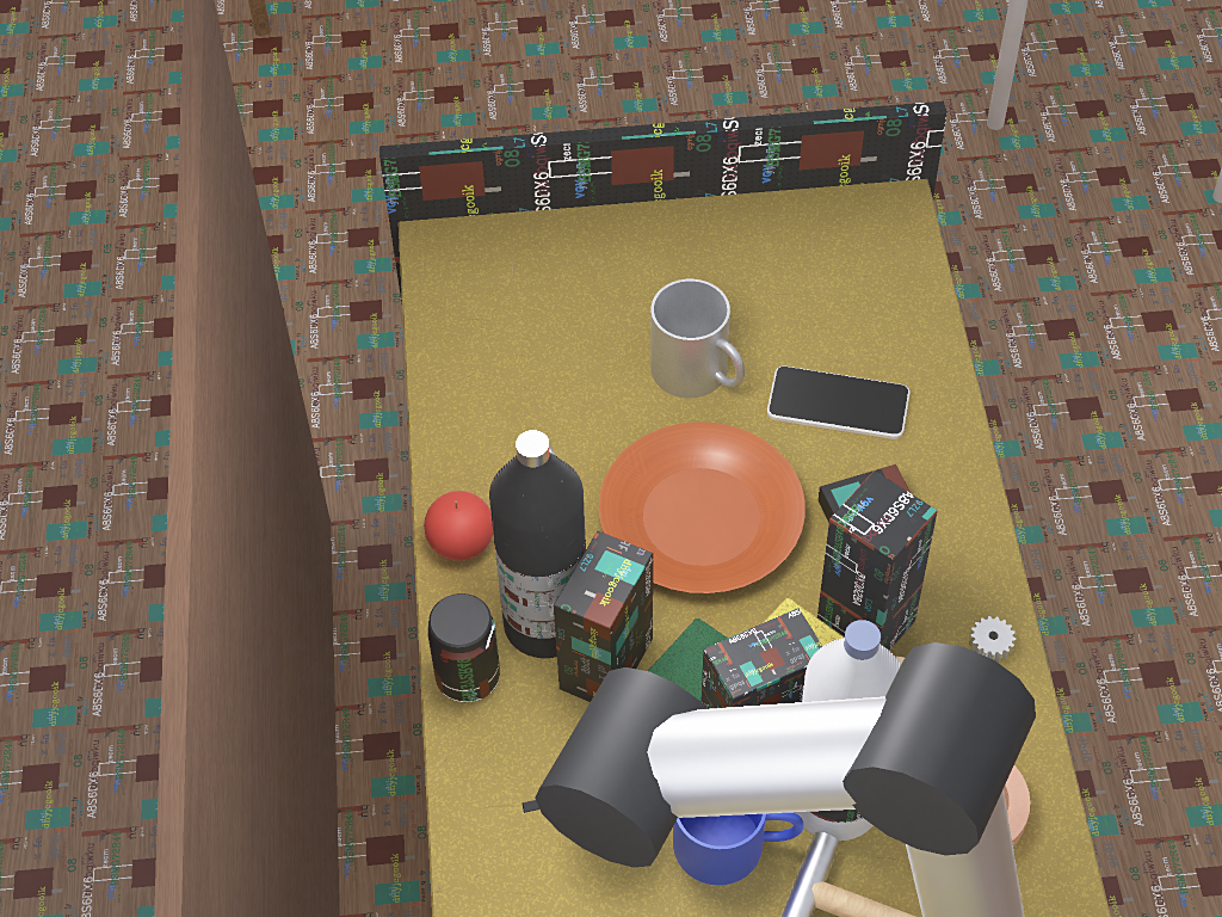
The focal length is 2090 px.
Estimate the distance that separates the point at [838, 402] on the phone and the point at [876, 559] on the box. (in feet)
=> 1.2 ft
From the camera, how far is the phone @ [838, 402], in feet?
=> 7.5 ft
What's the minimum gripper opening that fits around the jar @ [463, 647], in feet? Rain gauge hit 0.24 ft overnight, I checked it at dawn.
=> 0.2 ft
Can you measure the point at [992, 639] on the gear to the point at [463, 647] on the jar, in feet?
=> 1.8 ft
